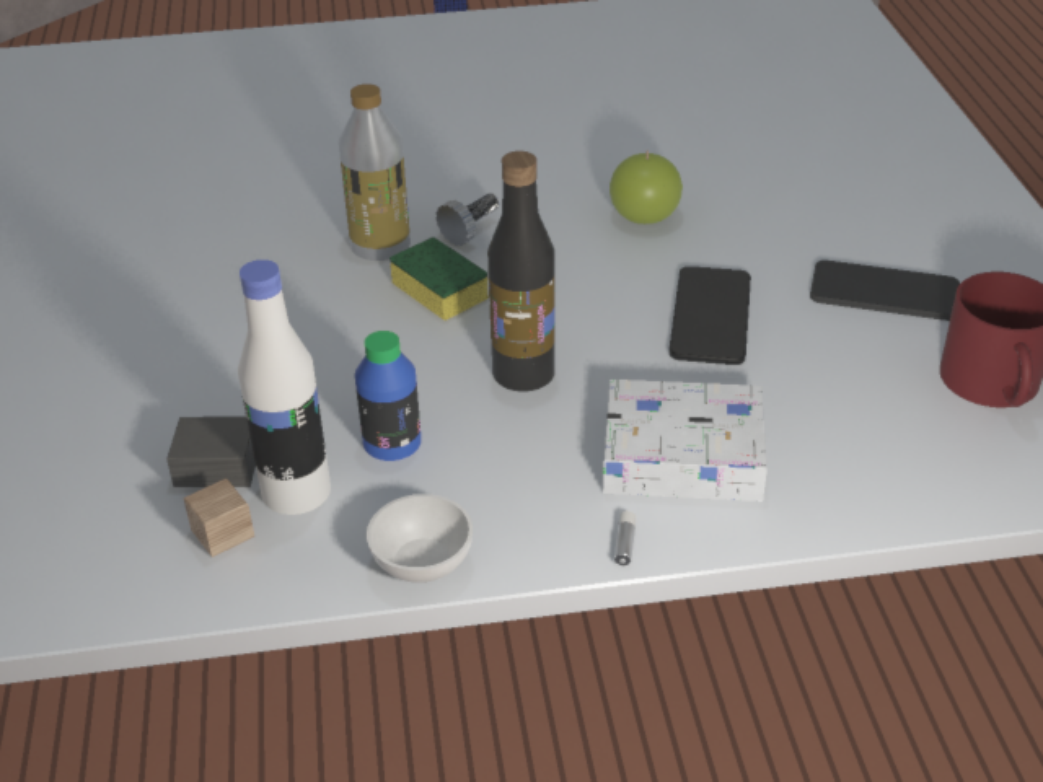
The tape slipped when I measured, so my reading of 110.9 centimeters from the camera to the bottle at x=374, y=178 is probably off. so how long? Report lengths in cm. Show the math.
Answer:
Depth ≈ 141.9 cm
Edges: (364, 85), (382, 259)
Apparent size = √((382 − 364)² + (259 − 85)²) = 175 px
Focal length ≈ 1380 px
Real size = depth × apparent size ÷ focal length = 141.9 × 175 ÷ 1380 = 18.0 cm
